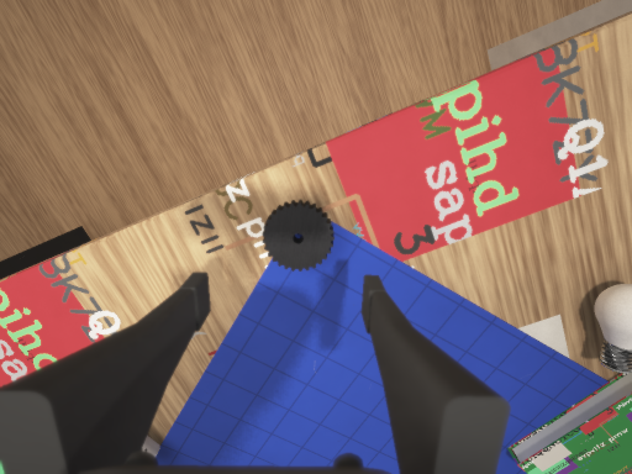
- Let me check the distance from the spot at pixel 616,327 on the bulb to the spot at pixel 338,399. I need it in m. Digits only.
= 0.173
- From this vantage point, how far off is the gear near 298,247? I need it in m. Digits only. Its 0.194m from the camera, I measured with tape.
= 0.194
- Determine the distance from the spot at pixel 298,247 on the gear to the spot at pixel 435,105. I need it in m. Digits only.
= 0.106
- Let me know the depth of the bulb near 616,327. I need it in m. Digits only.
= 0.195
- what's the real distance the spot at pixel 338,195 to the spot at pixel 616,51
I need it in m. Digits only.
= 0.157
